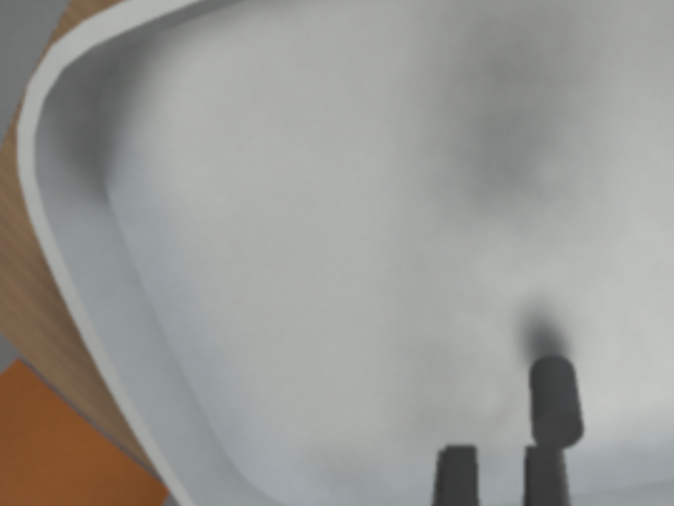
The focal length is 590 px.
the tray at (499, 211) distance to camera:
17.7cm
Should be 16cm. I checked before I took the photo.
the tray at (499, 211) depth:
16cm
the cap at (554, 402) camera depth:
15.3cm
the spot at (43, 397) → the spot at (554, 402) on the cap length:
172.1cm
